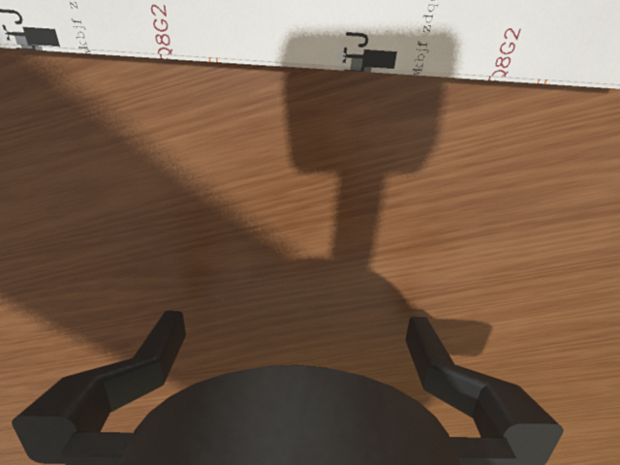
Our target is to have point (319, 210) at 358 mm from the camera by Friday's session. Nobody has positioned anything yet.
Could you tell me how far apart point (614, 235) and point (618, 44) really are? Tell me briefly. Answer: Measured point to point, point (614, 235) and point (618, 44) are 63 mm apart.
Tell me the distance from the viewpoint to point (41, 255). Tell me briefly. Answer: Relative to the camera, point (41, 255) sits at a depth of 124 mm.
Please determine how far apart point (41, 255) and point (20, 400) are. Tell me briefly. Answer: Straight-line distance, point (41, 255) to point (20, 400): 101 mm.
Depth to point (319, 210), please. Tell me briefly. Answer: The range from the camera to point (319, 210) is 111 mm.
